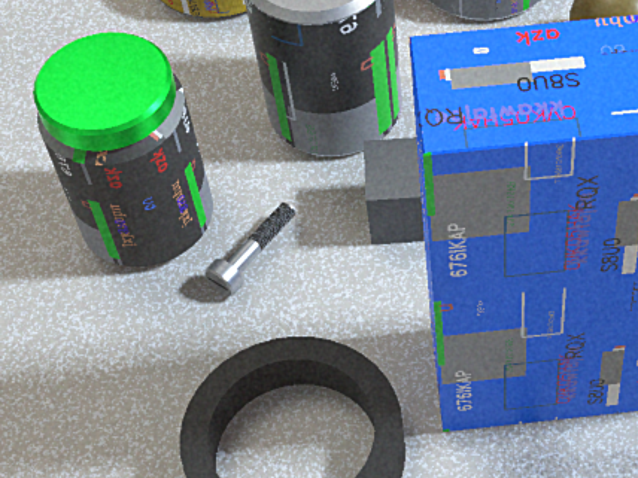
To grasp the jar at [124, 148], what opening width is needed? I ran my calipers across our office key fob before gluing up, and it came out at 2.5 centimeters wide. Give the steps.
Depth ≈ 68.9 cm
Opposite edges: (57, 171), (192, 126)
Size in pixels = √((192 - 57)² + (171 - 126)²) = 142 px
Focal length ≈ 1450 px
Real size = depth · size in pixels / focal length = 68.9 · 142 / 1450 = 6.7 cm
